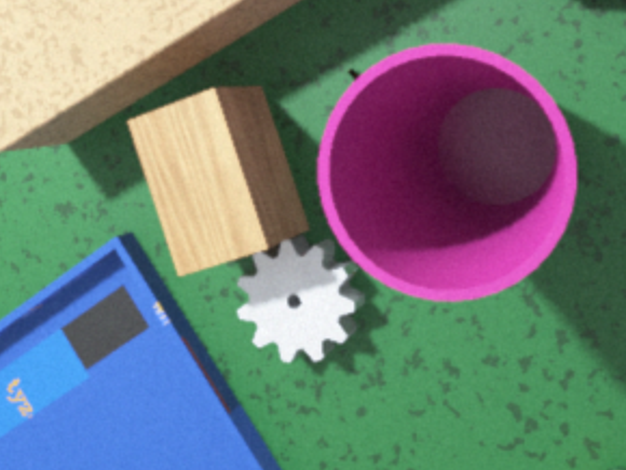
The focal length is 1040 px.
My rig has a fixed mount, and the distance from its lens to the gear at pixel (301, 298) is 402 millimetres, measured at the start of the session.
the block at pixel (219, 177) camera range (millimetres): 370
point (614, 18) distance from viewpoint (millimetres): 369
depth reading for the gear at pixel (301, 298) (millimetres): 402
